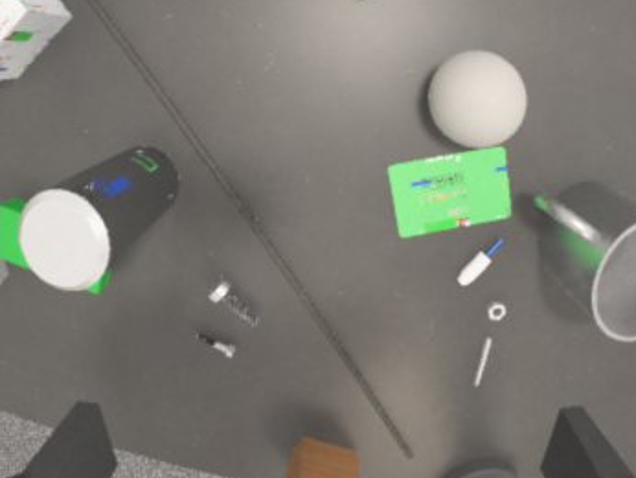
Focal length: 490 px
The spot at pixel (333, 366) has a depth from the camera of 39.2 centimetres.
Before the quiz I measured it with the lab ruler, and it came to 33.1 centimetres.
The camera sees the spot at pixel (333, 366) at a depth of 33.1 centimetres.
